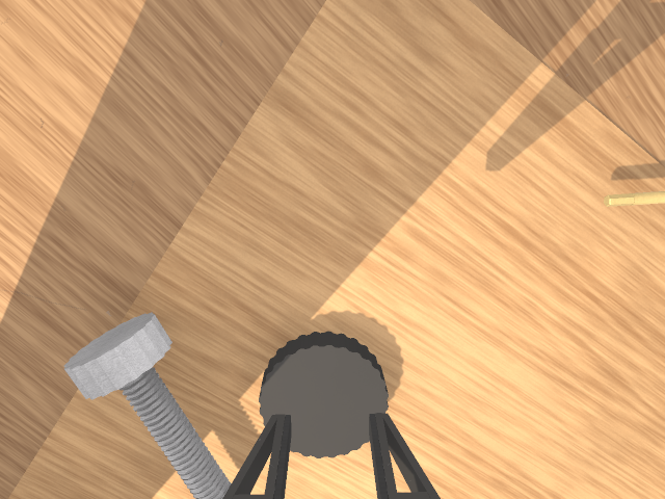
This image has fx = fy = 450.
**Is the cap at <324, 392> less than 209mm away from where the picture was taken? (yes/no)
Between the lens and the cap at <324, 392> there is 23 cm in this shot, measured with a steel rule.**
No.

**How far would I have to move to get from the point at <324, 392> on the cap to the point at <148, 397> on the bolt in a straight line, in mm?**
85mm.

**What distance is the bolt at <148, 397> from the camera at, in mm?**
213mm.

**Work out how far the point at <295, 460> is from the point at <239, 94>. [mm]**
201mm.

